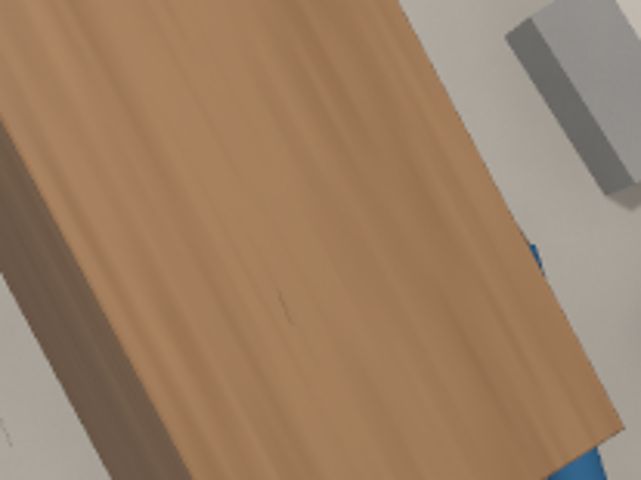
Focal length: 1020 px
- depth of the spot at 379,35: 5.9 inches
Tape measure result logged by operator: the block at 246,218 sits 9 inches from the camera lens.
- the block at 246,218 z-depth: 9 inches
